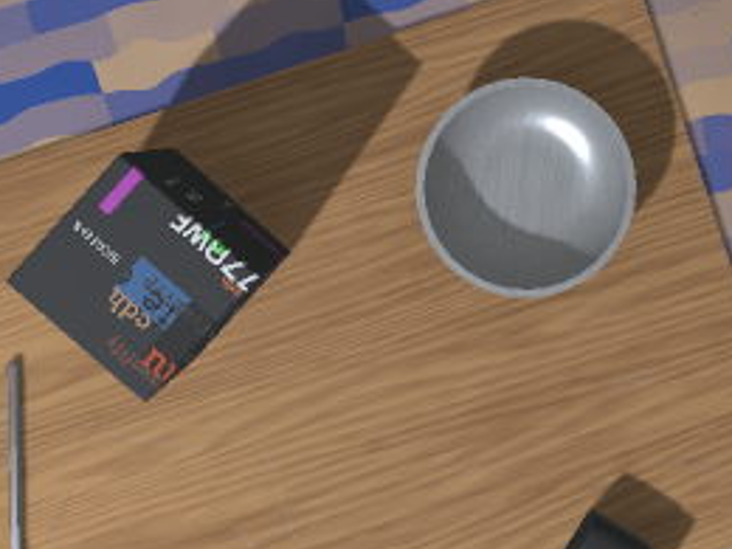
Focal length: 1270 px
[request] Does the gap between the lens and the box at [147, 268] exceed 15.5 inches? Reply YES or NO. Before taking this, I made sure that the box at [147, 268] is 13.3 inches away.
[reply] NO
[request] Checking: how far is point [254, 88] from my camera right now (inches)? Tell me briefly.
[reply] The camera is separated from point [254, 88] by 15.3 inches.
